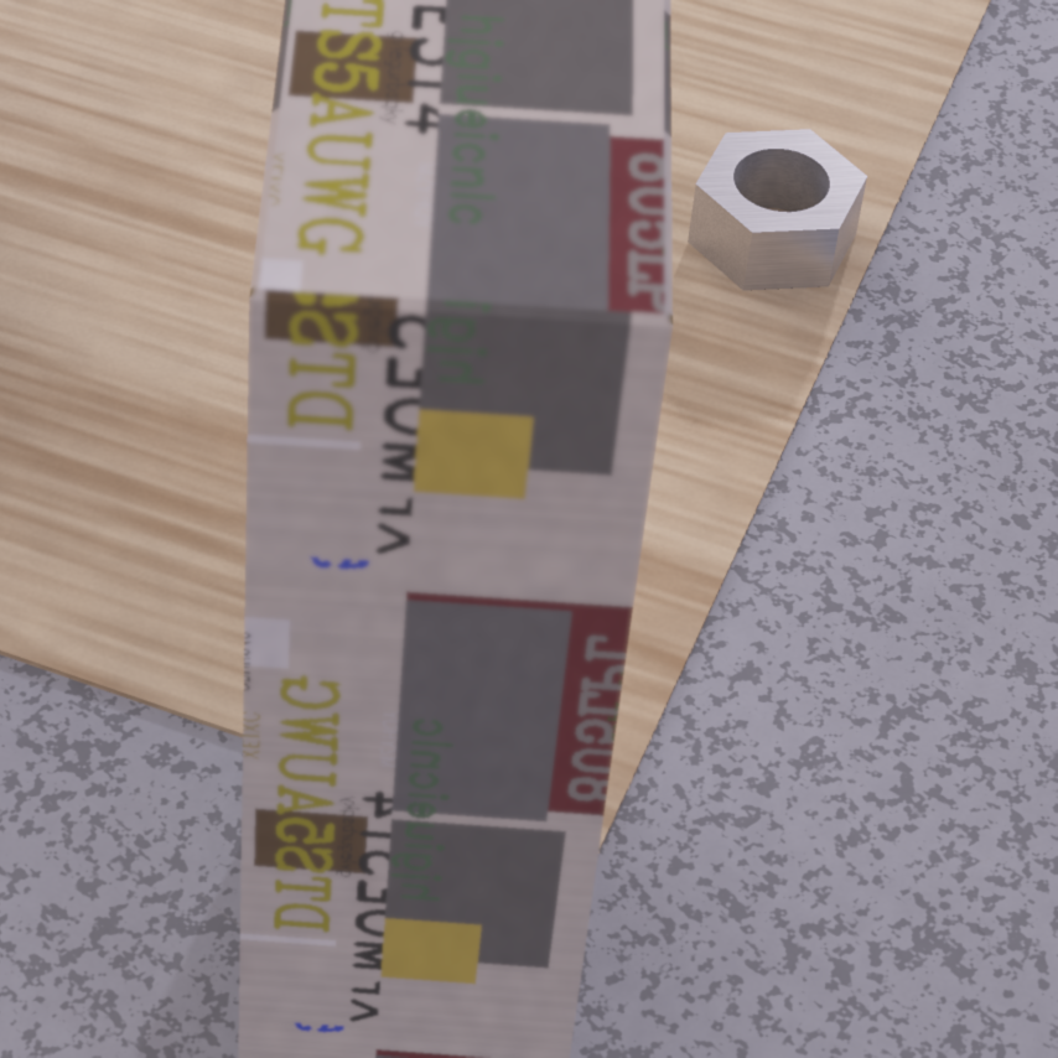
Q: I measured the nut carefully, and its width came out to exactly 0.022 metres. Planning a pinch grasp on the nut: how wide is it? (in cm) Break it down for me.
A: Physical span: about 2.2 cm (from the question)
There's nothing to calculate: the width is 2.2 cm.
